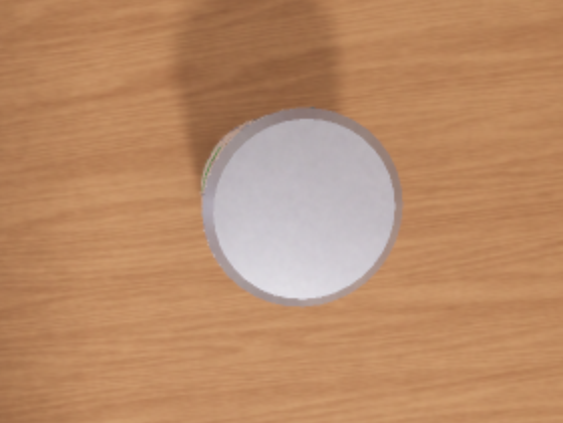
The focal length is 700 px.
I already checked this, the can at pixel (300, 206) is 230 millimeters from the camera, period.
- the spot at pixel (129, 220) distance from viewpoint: 319 millimeters
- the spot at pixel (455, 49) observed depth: 330 millimeters
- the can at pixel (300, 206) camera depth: 230 millimeters
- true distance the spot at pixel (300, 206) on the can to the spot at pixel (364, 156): 25 millimeters
